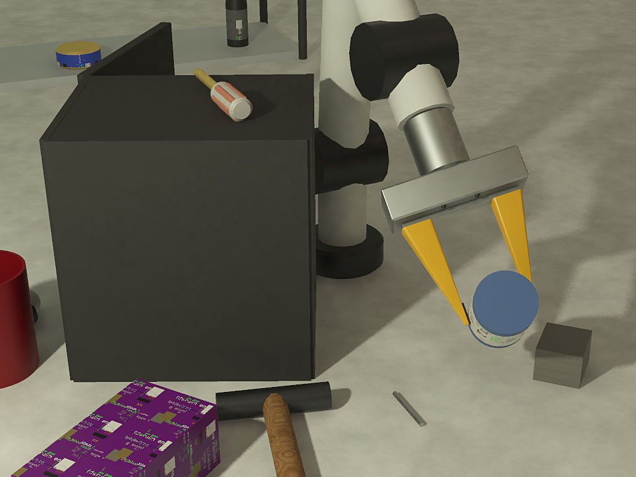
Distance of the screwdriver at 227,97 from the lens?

40.2 in

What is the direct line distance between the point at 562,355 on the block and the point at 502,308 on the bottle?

5.6 in

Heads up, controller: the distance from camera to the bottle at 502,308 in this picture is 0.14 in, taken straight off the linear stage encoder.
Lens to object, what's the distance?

That 0.14 in doesn't fit this picture. I'd estimate 37.6 in.

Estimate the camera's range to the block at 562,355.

41.8 in

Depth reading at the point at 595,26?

93.3 in

